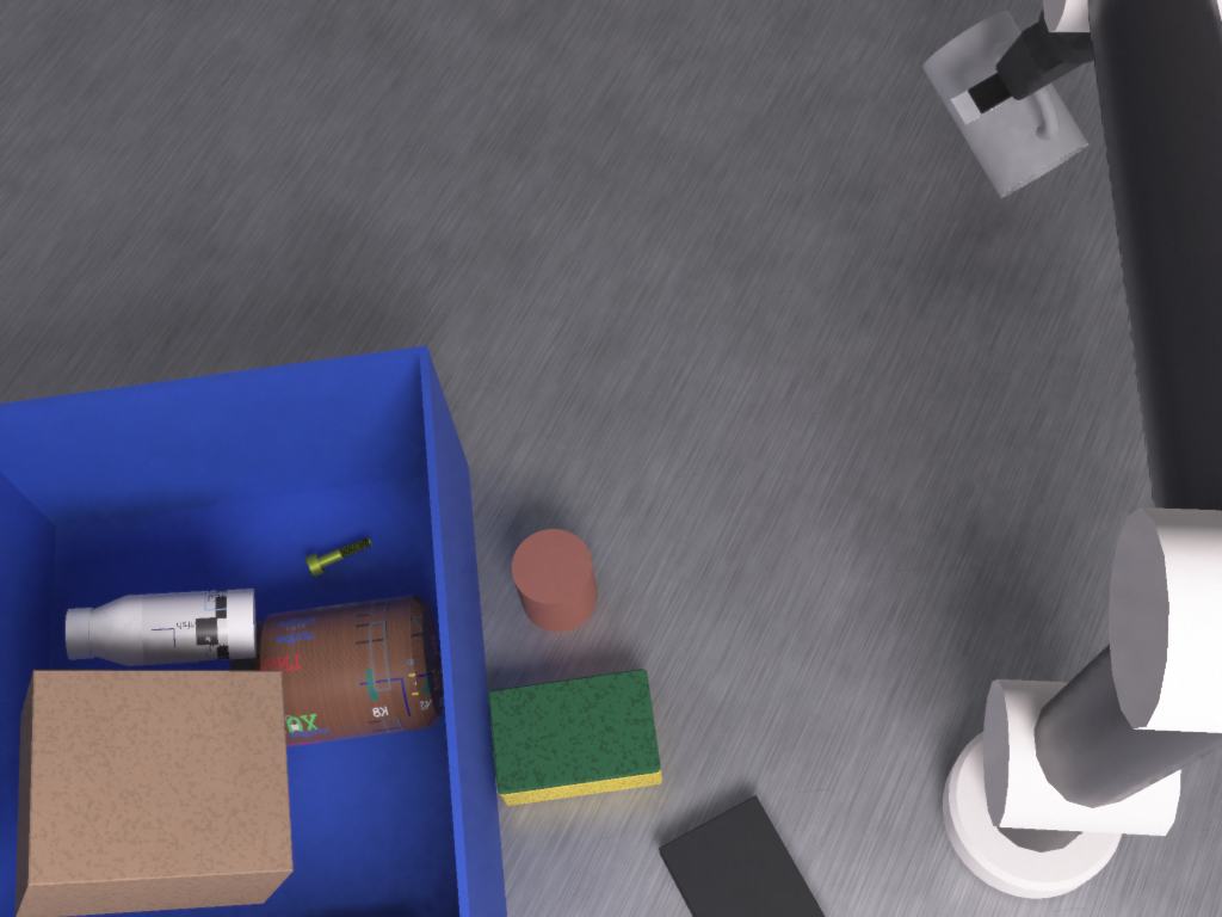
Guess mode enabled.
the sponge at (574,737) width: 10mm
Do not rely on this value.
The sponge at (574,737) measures 72mm across.
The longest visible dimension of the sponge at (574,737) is 101mm.
